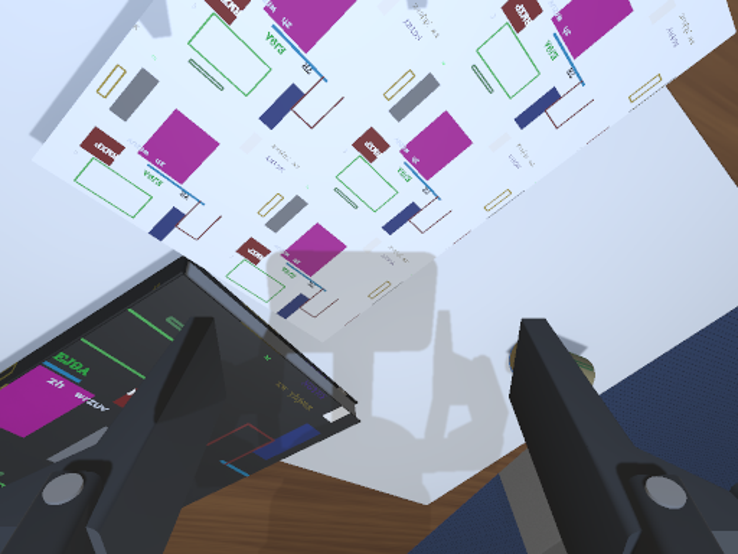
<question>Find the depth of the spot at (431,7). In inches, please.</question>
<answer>6.8 inches</answer>
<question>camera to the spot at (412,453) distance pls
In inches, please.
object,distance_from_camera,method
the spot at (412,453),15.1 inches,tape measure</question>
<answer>15.1 inches</answer>
